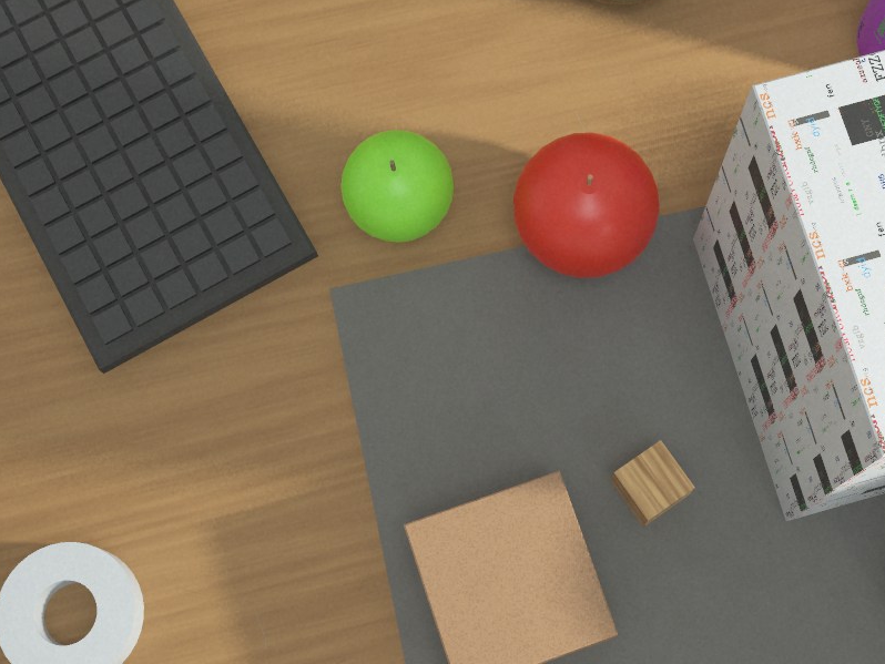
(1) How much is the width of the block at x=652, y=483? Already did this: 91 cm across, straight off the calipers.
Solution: It looks closer to 3.2 cm, so I'd double-check that 91 cm.
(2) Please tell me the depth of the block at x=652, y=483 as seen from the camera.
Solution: Close to 76.8 cm.
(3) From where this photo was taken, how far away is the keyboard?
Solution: The camera is 84.7 cm from the keyboard.
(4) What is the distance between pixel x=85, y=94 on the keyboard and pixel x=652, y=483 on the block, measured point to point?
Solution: About 37.5 cm.
